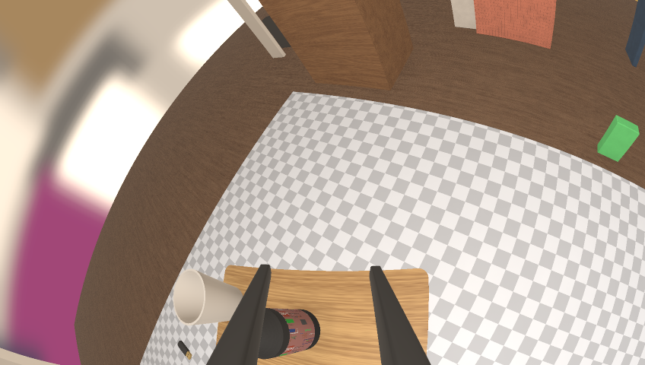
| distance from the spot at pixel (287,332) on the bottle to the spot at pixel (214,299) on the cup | 124 mm |
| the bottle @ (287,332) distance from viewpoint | 211 mm |
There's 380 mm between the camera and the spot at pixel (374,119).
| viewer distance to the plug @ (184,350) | 325 mm |
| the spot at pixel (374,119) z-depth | 380 mm |
